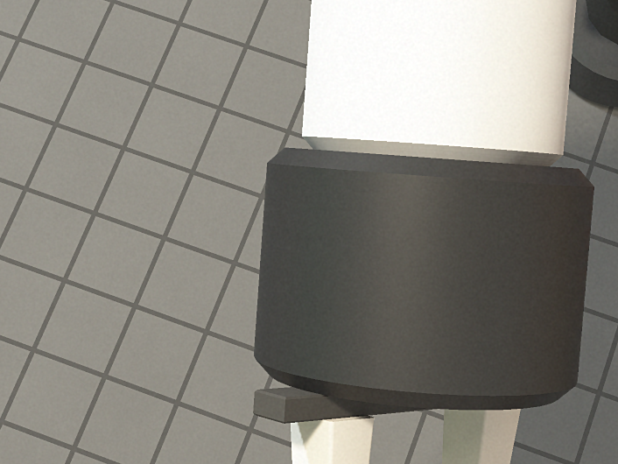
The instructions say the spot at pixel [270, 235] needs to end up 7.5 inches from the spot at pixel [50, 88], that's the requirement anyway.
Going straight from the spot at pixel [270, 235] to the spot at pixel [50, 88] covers 14.5 inches.
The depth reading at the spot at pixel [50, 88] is 26.8 inches.
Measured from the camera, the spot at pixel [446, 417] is 14.6 inches away.
